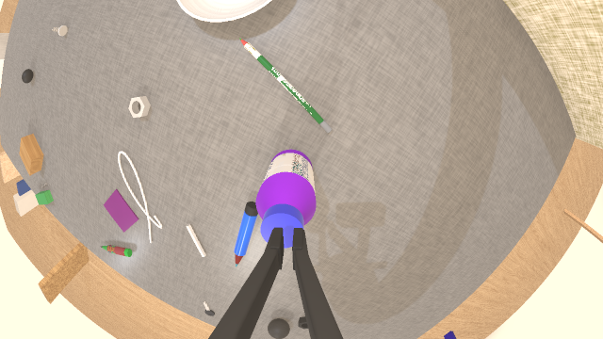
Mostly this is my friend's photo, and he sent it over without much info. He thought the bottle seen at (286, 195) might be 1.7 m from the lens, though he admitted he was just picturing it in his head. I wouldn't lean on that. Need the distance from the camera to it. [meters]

~0.166 m

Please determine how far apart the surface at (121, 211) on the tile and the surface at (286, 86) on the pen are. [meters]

~0.334 m

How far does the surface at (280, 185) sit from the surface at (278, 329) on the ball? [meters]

~0.32 m

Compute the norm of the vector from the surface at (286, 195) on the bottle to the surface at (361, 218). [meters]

~0.159 m

